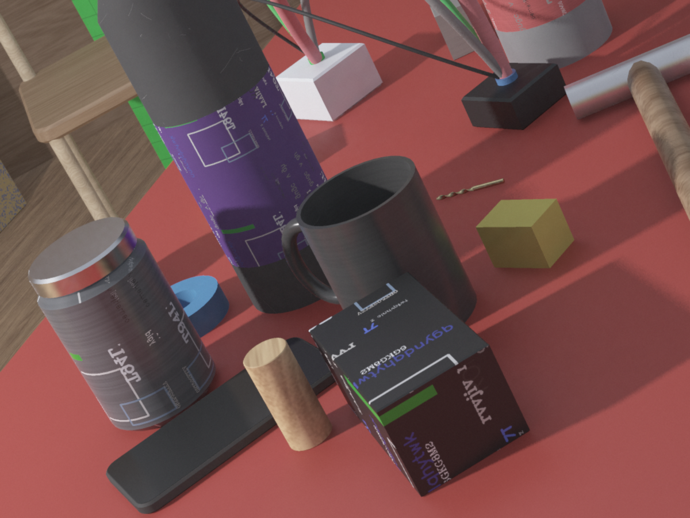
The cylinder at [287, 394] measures 27 millimeters across.
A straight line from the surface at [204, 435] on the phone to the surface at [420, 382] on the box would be 209 millimeters long.
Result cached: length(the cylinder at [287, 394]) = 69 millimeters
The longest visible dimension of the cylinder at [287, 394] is 69 millimeters.
